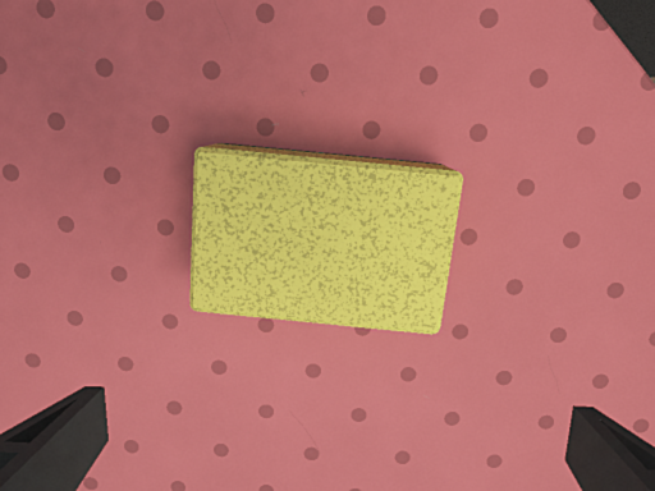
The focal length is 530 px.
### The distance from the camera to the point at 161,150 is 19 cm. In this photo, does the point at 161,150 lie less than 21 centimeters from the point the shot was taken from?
yes

